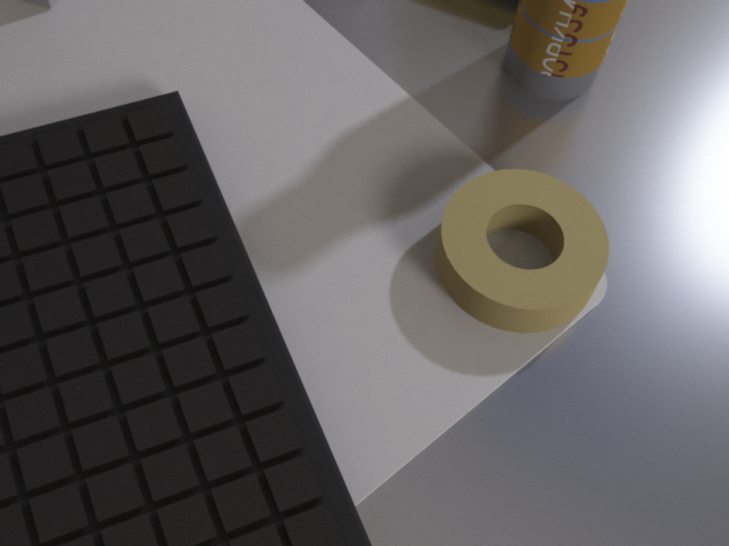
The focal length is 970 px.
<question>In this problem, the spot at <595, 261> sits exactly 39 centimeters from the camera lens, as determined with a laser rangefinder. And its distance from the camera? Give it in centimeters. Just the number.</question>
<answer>39</answer>
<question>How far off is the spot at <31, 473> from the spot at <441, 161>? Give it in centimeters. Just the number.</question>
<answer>21.6</answer>
